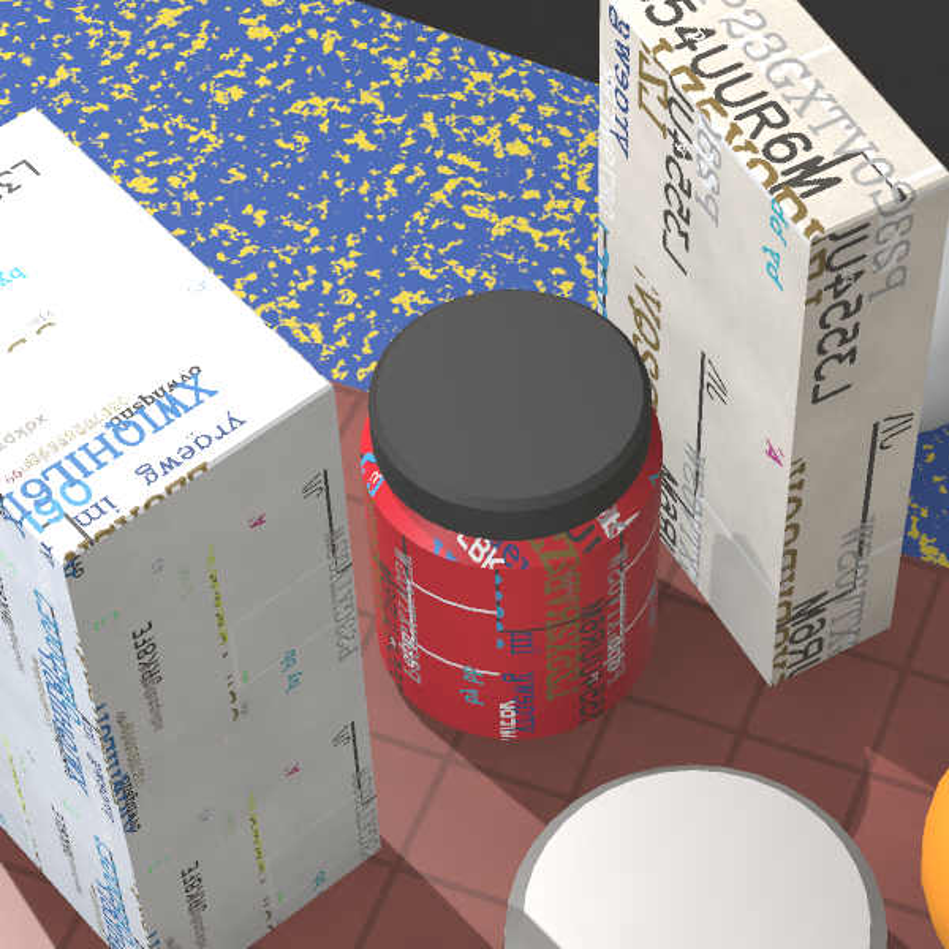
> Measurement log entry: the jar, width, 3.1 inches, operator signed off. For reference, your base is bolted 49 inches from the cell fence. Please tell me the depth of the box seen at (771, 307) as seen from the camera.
30.4 inches.
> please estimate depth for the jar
31.1 inches.
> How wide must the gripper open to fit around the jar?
3.1 inches.
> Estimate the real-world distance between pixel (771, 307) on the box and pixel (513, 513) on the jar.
3.3 inches.
